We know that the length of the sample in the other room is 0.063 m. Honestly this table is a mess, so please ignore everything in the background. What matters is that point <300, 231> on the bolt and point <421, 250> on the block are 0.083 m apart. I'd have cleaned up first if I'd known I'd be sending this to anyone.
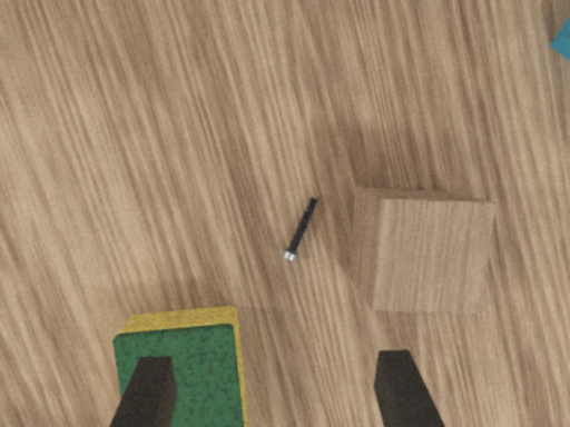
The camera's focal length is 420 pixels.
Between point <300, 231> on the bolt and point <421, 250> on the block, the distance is 0.083 m.
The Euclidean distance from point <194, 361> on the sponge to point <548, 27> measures 0.314 m.
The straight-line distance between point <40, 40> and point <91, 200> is 0.104 m.
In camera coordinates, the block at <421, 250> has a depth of 0.23 m.
